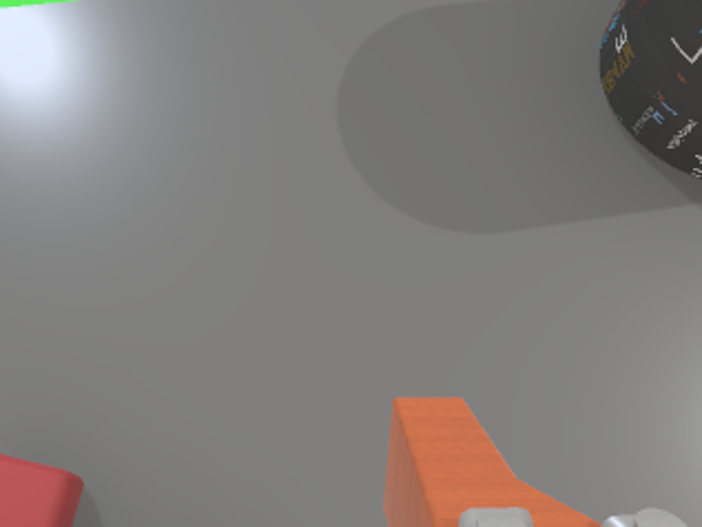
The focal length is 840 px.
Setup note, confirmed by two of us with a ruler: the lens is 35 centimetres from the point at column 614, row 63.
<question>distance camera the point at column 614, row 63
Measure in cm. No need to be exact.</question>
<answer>35 centimetres</answer>
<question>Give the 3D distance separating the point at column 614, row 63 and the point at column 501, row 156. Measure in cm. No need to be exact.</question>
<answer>around 6 centimetres</answer>
